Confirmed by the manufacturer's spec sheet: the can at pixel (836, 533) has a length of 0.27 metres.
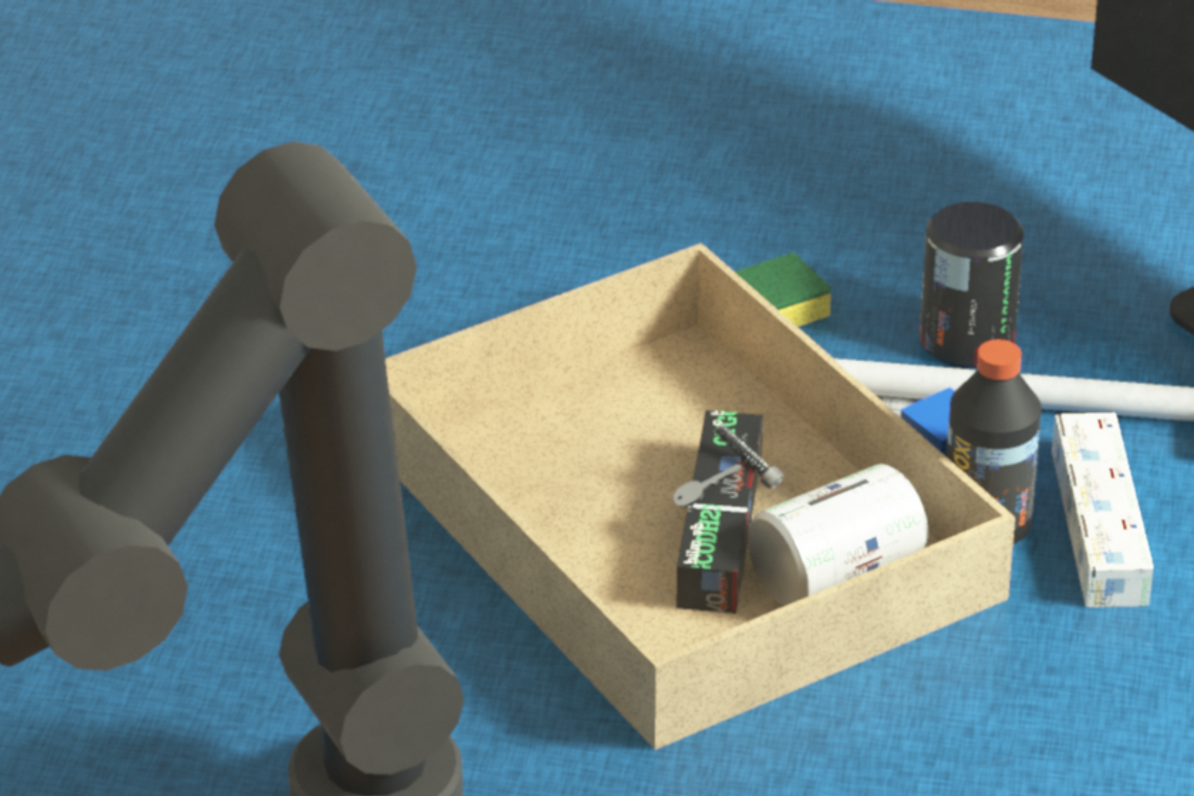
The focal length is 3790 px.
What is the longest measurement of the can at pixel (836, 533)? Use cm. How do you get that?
Physical size = 27.0 cm (as stated)
Answer: 27.0 cm
